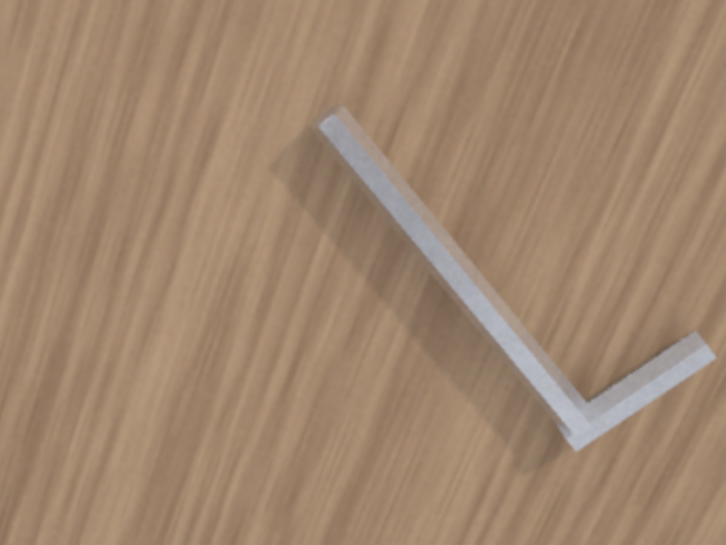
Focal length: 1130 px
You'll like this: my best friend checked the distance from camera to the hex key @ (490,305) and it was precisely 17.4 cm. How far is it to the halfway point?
8.7 cm
